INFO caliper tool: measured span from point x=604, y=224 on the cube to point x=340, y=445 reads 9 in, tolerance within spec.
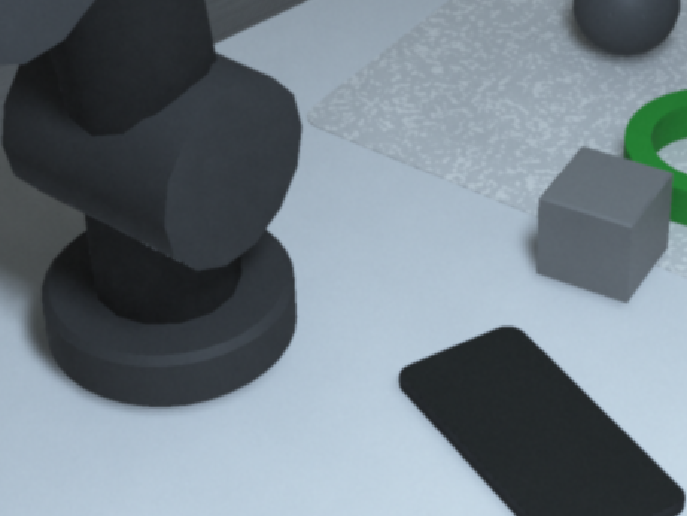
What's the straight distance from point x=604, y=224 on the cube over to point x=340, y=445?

9 in

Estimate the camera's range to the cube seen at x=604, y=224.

The depth is 55.4 in.

